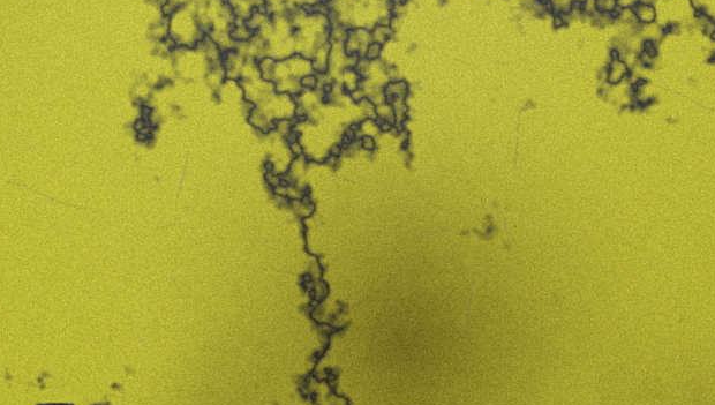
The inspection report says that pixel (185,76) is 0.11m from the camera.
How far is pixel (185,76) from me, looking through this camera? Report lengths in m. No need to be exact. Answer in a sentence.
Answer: The distance from the camera to pixel (185,76) is 0.11m.
